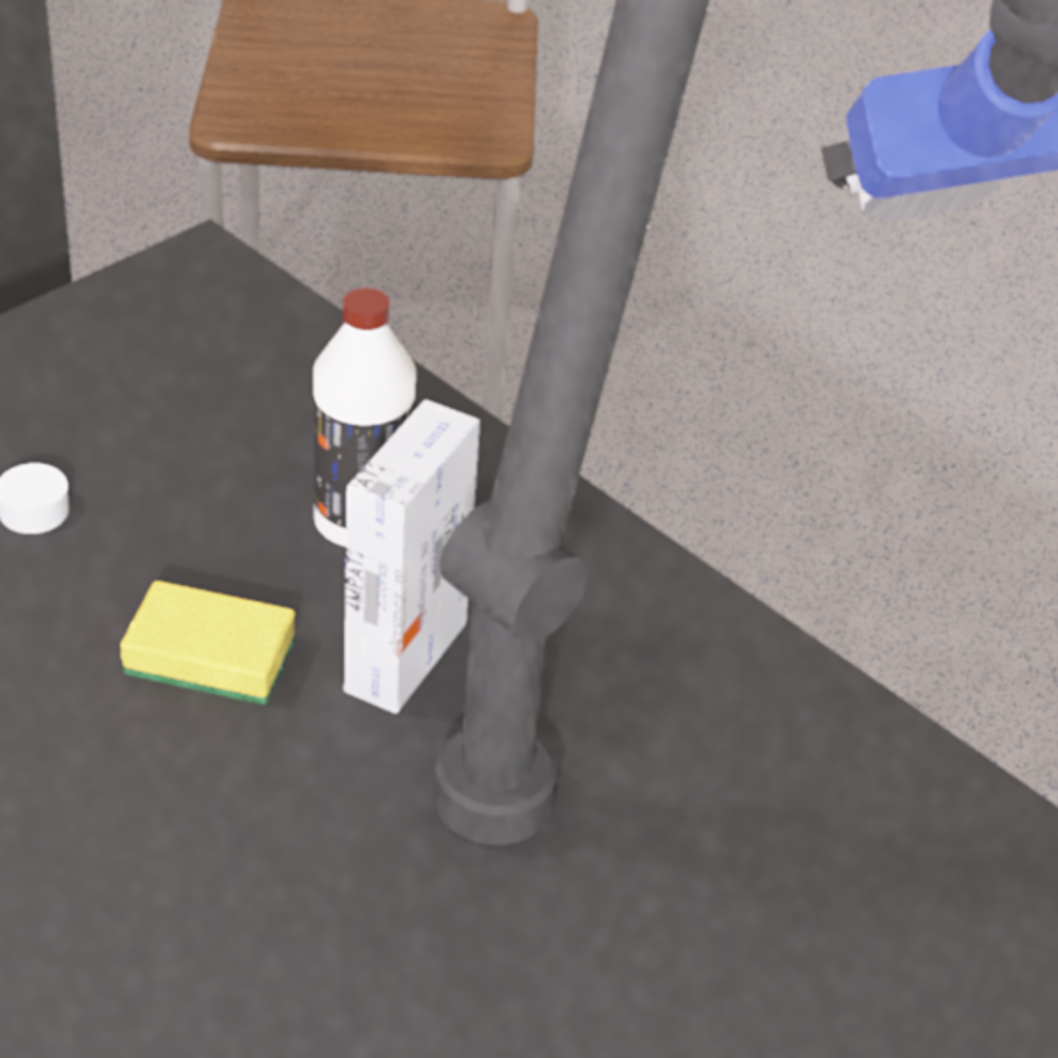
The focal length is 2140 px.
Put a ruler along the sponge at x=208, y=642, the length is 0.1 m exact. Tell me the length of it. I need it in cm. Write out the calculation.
Real size ≈ 10.0 cm, as given
Answer: 10.0 cm
